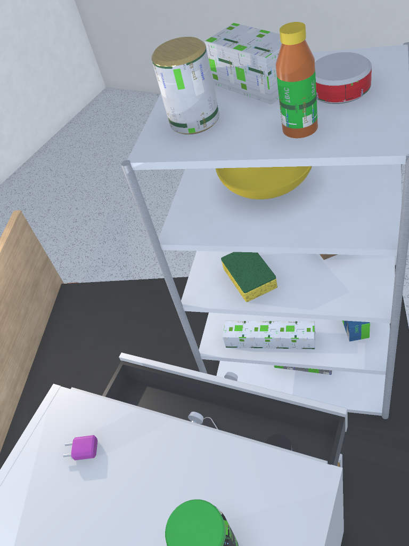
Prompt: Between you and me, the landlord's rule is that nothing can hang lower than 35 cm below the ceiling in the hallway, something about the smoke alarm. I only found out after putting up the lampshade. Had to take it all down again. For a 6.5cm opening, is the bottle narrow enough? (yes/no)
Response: Yes.

